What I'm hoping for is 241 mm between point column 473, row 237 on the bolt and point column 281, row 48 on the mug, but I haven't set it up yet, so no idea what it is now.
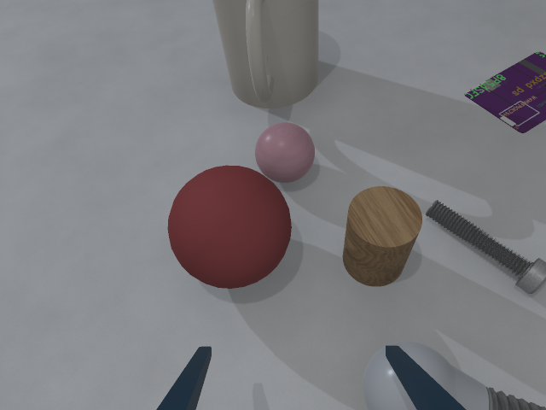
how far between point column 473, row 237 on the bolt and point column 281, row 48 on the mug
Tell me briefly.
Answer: Roughly 174 mm in a straight line.
